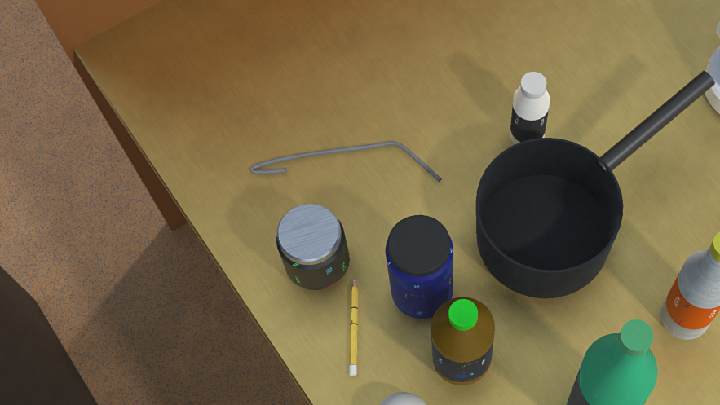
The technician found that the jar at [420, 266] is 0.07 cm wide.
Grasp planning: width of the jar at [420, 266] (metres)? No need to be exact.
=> It looks closer to 0.07 m, so I'd double-check that 0.07 cm.
